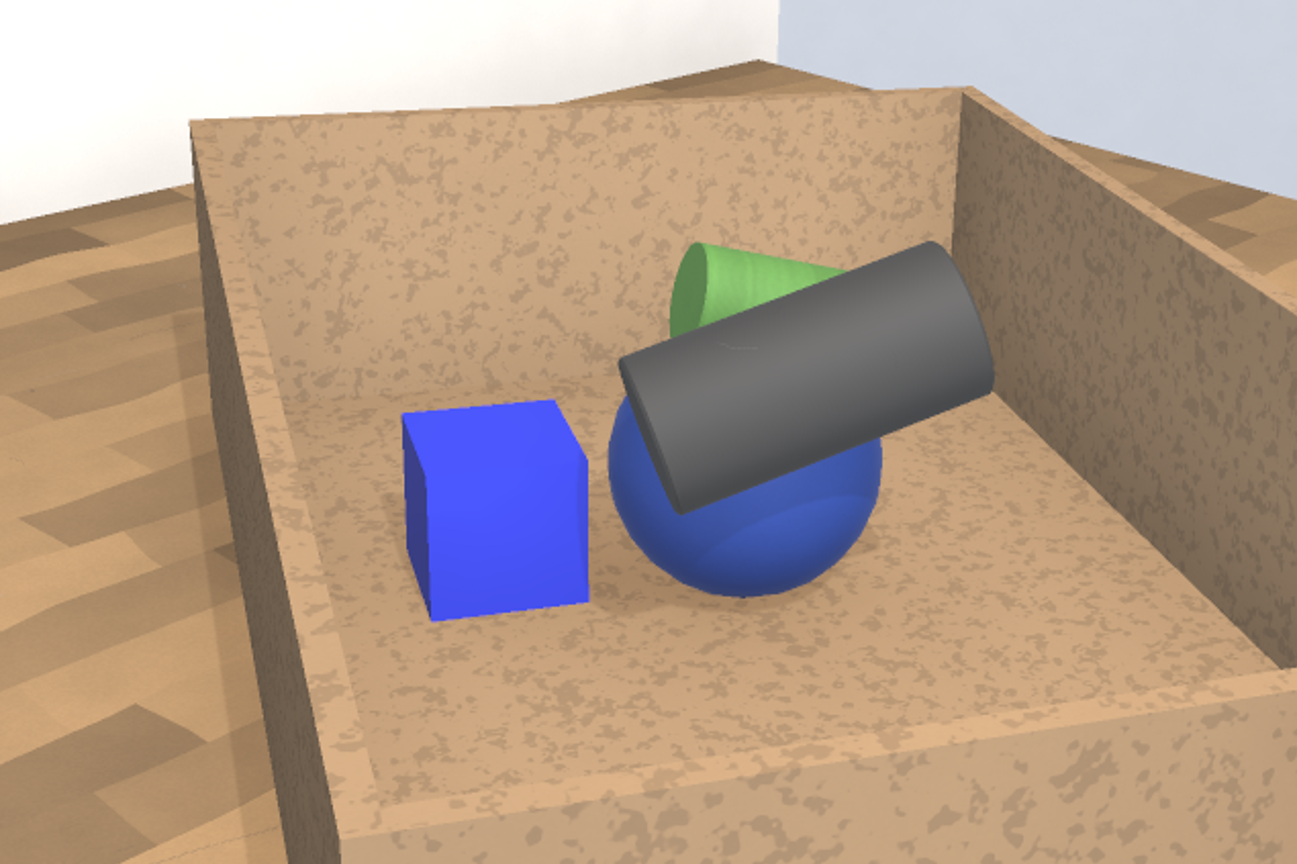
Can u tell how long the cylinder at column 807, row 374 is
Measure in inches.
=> 2.6in.
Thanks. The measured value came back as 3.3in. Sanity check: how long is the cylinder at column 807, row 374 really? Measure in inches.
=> 3.3in.
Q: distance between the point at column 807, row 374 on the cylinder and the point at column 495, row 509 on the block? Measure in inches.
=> 4in.
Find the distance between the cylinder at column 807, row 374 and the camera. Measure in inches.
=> 18.9in.
